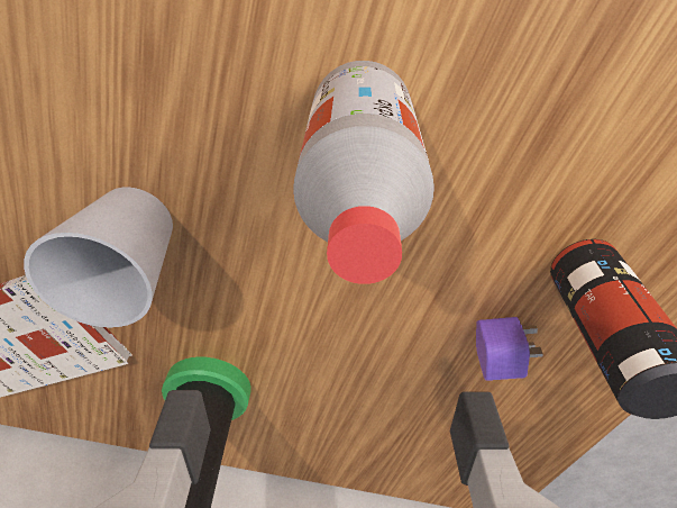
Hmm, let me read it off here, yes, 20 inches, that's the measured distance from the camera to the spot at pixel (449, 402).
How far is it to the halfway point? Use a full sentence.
That would be 10 inches.
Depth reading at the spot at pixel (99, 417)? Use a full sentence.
Seen from the camera, the spot at pixel (99, 417) lies at a depth of 21.5 inches.
